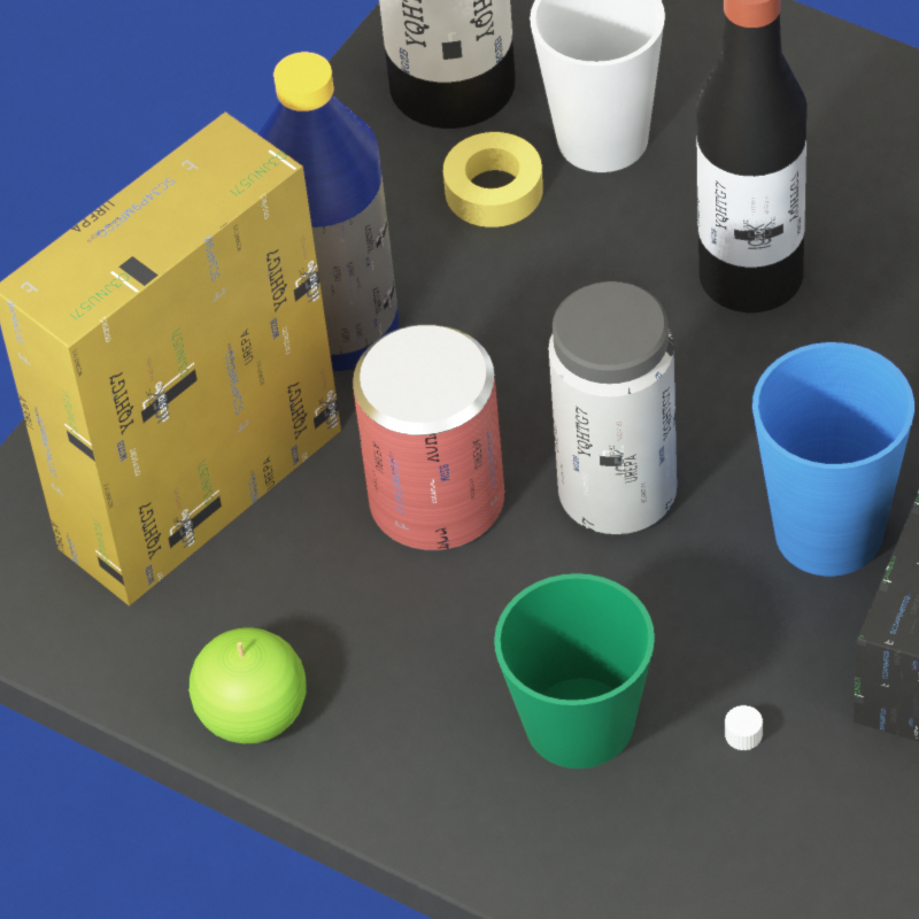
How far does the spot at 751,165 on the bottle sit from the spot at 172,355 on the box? Around 1.1 feet.
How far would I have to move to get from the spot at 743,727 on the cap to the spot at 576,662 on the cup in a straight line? Around 0.3 feet.
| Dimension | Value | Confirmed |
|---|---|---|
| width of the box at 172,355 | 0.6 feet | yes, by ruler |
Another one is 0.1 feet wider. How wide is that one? 0.7 feet.
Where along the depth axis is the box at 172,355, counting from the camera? Around 5.9 feet.
